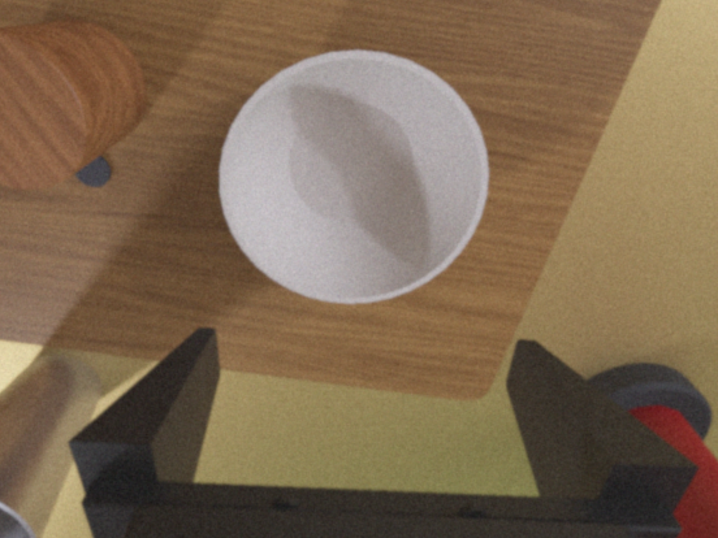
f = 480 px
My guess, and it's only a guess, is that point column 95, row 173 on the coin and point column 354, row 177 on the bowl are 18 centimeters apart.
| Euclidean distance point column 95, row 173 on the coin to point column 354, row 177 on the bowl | 13.6 centimeters |
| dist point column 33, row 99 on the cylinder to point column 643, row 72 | 26.1 centimeters |
